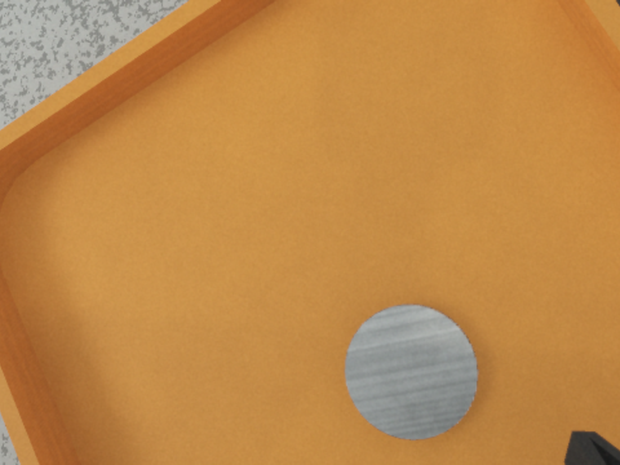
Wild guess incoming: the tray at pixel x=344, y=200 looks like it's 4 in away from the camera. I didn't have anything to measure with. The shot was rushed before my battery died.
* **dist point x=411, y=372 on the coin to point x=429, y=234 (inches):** 1
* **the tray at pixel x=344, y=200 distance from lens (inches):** 5
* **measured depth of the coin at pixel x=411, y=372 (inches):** 4
